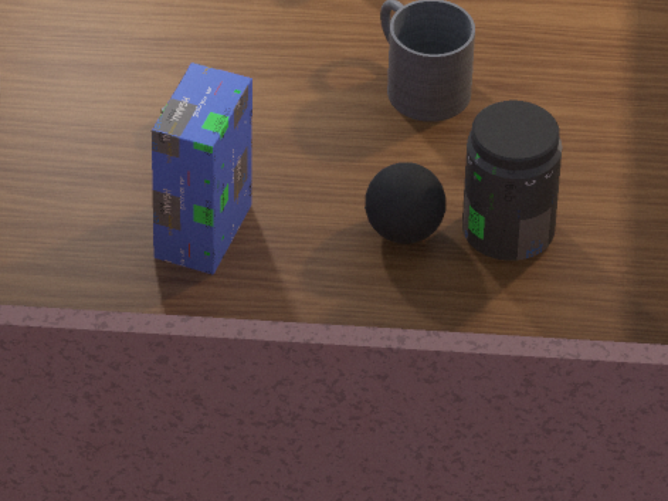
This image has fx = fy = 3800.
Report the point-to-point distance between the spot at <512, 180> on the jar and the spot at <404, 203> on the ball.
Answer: approximately 0.1 meters
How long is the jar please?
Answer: approximately 0.14 meters
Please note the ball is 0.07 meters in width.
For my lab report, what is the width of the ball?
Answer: 0.07 meters
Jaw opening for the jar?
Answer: approximately 0.08 meters
